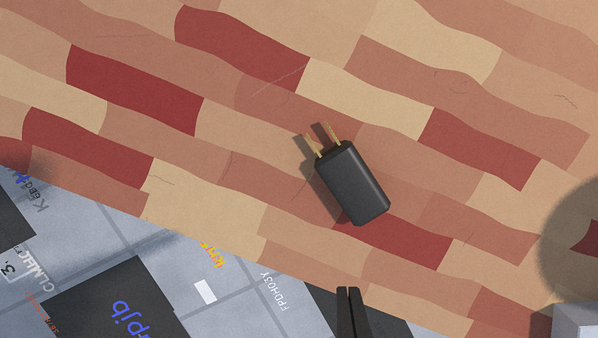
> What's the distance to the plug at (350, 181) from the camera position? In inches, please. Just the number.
8.7
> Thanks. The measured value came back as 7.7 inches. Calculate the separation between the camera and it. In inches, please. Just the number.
7.7
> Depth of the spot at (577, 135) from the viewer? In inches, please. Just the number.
8
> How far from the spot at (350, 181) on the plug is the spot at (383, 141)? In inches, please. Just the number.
1.2
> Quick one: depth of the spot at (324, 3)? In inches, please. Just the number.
7.5
